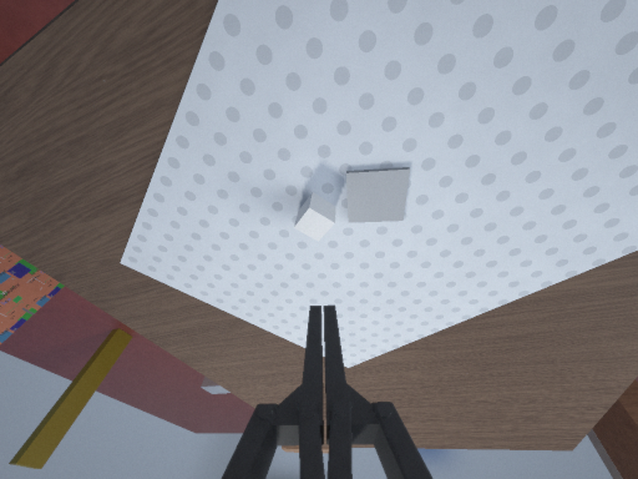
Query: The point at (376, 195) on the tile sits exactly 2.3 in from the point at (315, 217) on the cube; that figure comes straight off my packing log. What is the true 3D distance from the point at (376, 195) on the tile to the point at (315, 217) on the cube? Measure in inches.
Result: 2.3 in
